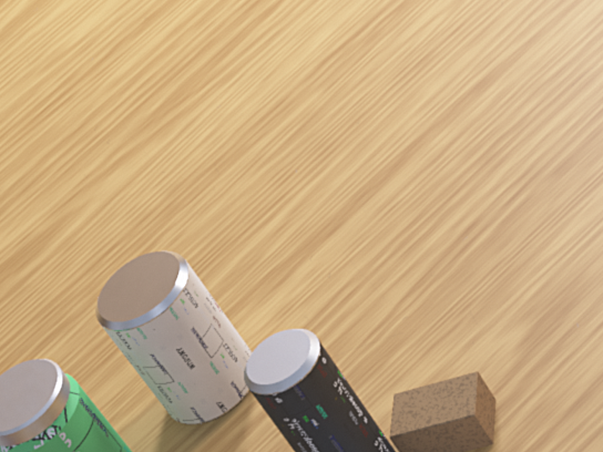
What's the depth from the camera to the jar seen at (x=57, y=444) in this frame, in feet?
5.1 feet
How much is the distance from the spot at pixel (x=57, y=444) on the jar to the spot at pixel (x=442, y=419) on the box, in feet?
0.9 feet
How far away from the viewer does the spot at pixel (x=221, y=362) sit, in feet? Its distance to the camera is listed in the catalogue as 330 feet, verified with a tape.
Roughly 5.2 feet. The 330 feet figure must have the wrong number or unit.
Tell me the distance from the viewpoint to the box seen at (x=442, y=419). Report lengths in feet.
4.8 feet
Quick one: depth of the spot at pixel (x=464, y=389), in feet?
4.8 feet
